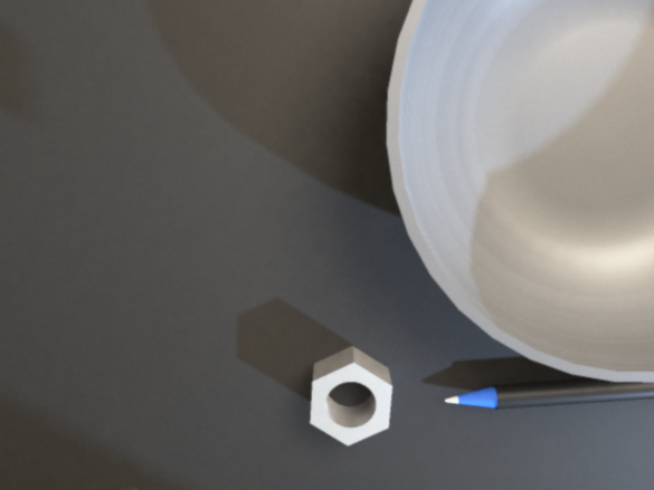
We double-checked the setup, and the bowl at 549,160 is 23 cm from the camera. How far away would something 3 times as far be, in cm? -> 69 cm
